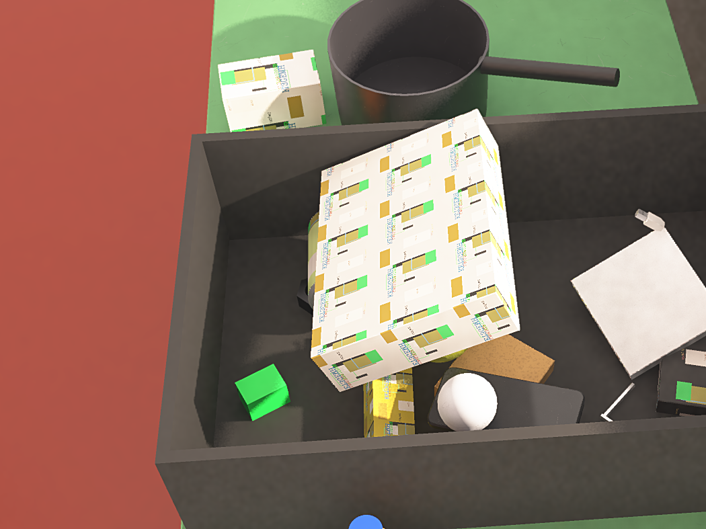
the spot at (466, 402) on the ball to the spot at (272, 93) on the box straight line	0.552 m
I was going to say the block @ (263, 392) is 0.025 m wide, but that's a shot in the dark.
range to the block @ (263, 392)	1.189 m
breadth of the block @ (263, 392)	0.047 m
